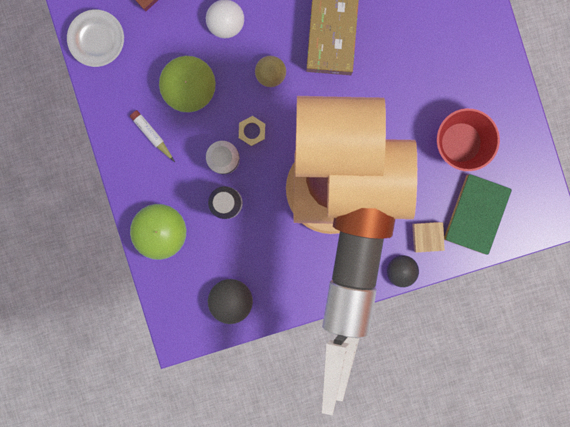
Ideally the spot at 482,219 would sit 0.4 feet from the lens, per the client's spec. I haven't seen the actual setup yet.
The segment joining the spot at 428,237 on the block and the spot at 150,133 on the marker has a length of 1.4 feet.
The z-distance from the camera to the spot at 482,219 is 9 feet.
